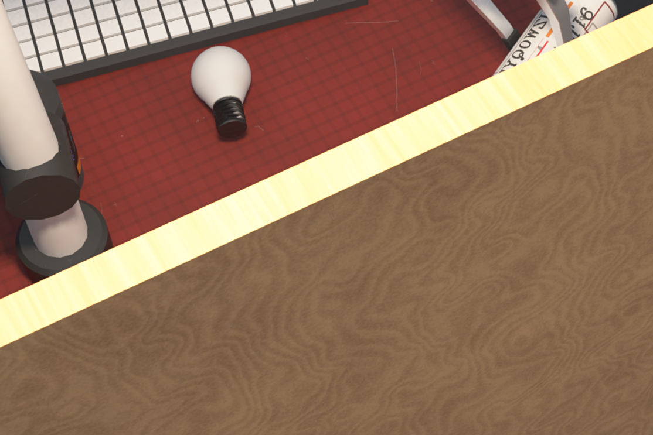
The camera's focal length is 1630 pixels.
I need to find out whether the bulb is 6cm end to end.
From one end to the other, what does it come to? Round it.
8cm, roughly.
